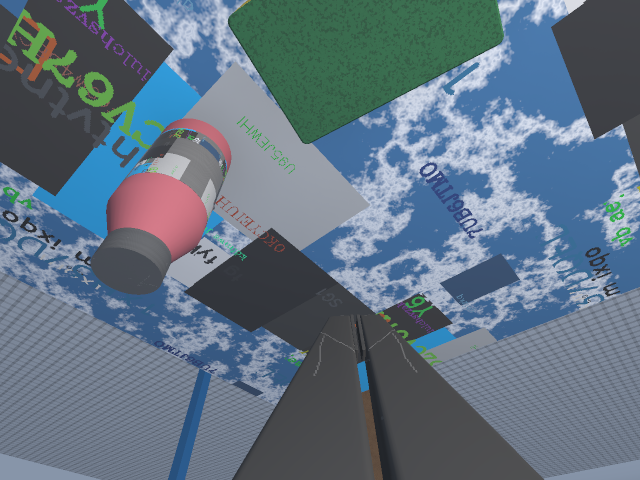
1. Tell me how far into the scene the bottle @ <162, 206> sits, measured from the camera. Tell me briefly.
I'd estimate 167mm.
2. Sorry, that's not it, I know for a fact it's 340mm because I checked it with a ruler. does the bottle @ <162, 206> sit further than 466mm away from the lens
No
